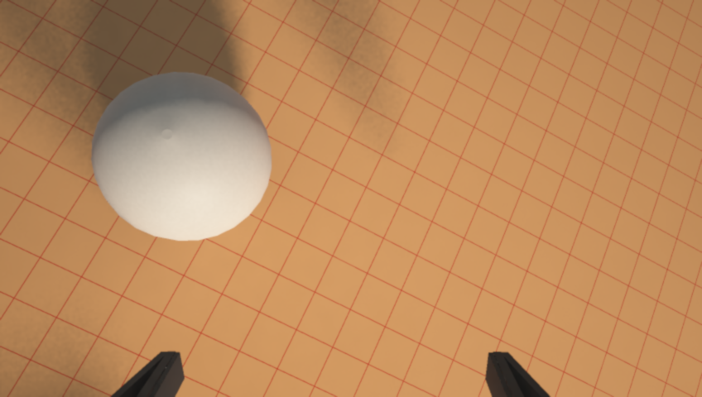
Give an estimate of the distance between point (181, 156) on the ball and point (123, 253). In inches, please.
2.1 in.

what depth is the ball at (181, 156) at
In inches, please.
3.5 in.

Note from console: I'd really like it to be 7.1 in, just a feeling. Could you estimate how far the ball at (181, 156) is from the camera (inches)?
3.5 in.

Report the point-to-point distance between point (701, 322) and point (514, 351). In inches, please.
2.9 in.

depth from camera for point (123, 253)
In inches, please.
4.9 in.

